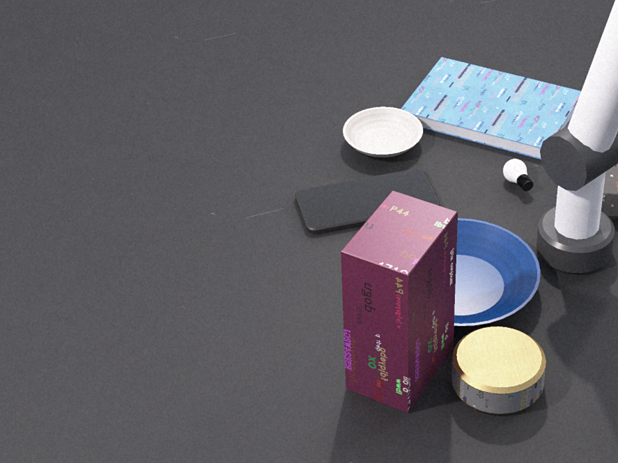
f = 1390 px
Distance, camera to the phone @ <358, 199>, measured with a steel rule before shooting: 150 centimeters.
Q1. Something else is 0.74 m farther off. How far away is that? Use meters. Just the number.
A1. 2.24

